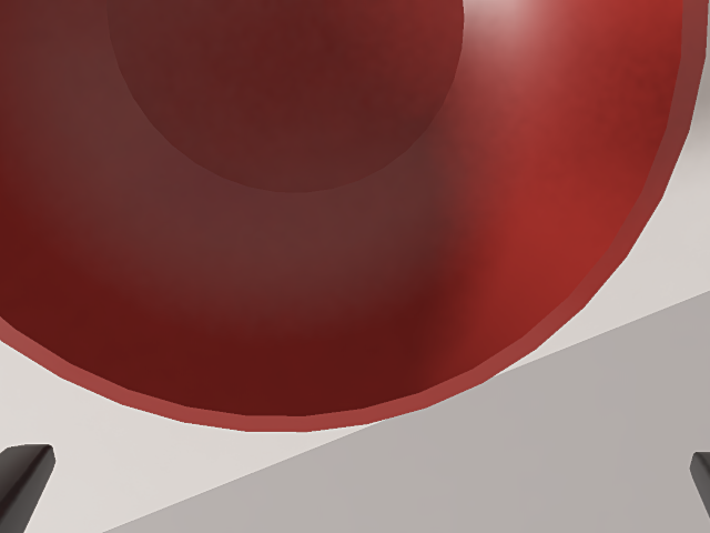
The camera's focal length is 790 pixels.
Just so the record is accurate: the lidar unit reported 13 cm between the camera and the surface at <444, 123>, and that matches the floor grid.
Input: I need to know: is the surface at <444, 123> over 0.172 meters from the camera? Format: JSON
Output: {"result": false}
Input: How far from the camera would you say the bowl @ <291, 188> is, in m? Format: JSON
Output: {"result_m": 0.137}
